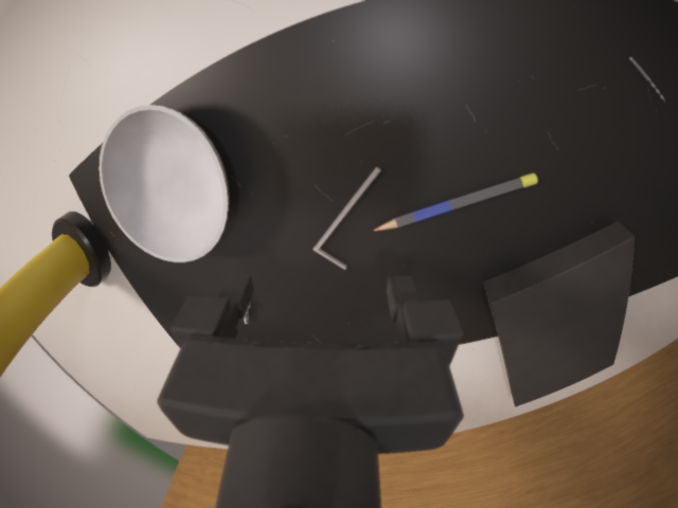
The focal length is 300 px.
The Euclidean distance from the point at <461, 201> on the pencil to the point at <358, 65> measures 10 centimeters.
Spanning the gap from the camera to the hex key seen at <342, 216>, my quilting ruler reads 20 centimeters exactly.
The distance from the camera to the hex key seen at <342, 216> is 20 centimeters.
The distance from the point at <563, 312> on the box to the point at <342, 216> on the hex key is 19 centimeters.
